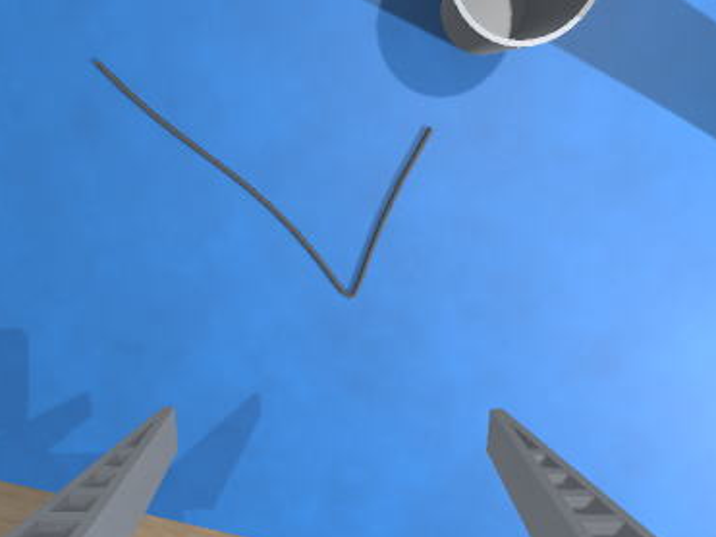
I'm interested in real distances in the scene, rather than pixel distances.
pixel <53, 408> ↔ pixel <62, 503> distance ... 361 mm
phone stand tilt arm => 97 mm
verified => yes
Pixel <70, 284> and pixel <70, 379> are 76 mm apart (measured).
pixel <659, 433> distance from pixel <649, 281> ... 124 mm
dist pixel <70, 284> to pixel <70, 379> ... 76 mm
